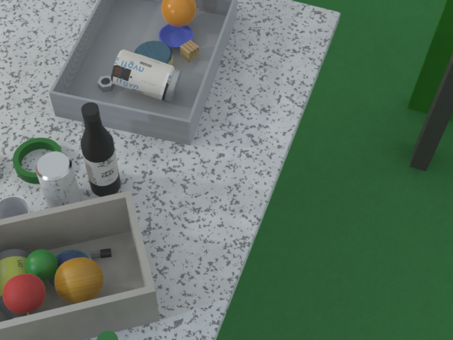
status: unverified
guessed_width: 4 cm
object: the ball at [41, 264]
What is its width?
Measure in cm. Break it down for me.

Distance ≈ 118.0 cm
Edge pixels: (27, 256), (55, 271)
Span in the image = sqrt((55 - 27)^2 + (271 - 256)^2) = 32 px
Focal length ≈ 690 px
Real span = distance * span in the image / focal length = 118.0 * 32 / 690 = 5.5 cm
